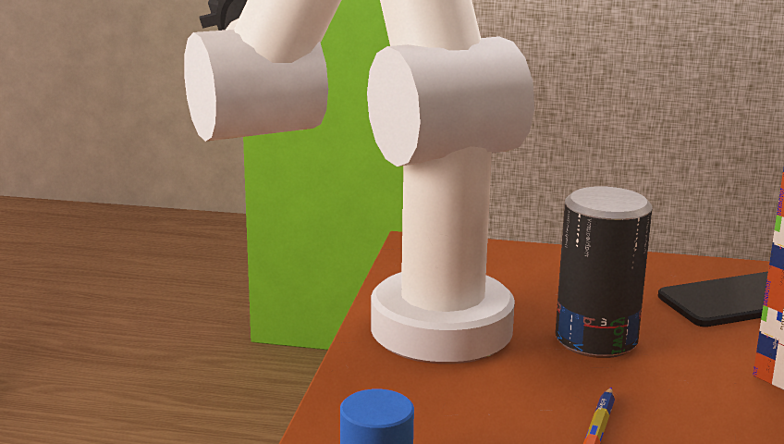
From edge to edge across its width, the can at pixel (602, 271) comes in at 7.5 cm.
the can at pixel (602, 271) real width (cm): 7.5
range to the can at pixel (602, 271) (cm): 96.6
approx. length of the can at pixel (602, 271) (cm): 15.7
